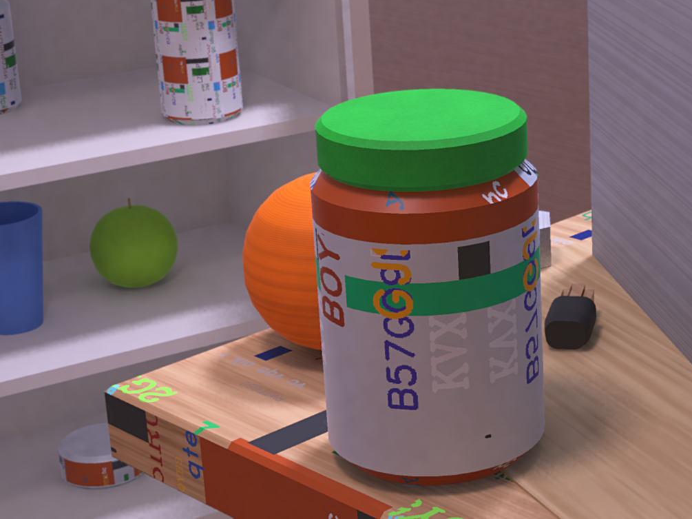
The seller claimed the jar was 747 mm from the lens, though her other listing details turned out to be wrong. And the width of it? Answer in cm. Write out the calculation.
Distance ≈ 54.1 cm
Edge pixels: (318, 293), (540, 280)
Span in pixels = √((540 − 318)² + (293 − 280)²) = 222 px
Focal length ≈ 1800 px
True span = distance × span in pixels ÷ focal length = 54.1 × 222 ÷ 1800 = 6.7 cm
